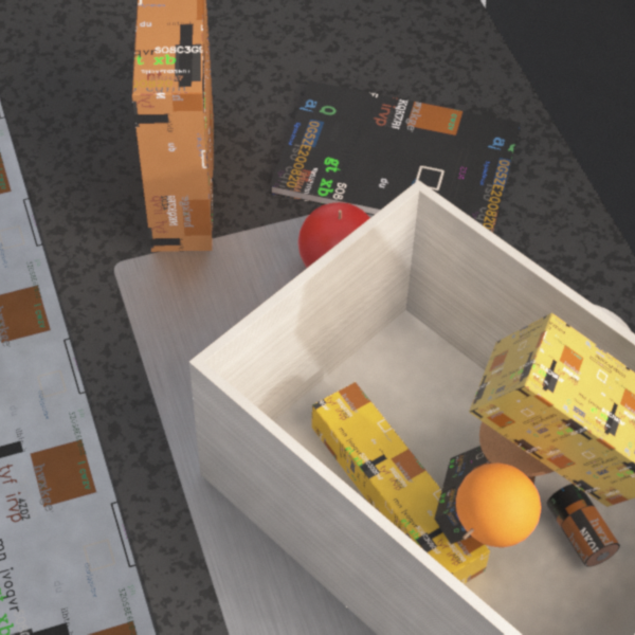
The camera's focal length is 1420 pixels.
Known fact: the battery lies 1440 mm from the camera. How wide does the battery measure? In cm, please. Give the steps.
Depth = 144.0 cm (as stated)
Edge pixels: (566, 535), (599, 514)
Span in pixels = √((599 − 566)² + (535 − 514)²) = 39 px
Physical span = depth × span in pixels ÷ focal length = 144.0 × 39 ÷ 1420 = 4.0 cm
